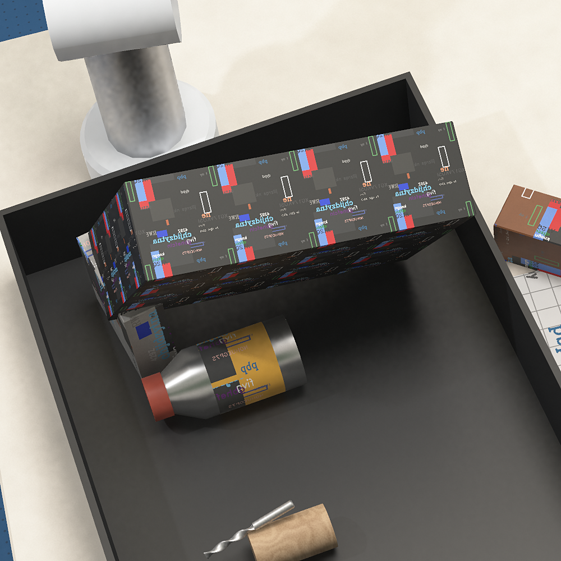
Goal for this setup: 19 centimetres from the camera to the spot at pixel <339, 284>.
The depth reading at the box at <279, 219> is 125 centimetres.
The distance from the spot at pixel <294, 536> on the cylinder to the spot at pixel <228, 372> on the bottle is 12 centimetres.
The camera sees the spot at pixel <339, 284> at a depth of 142 centimetres.
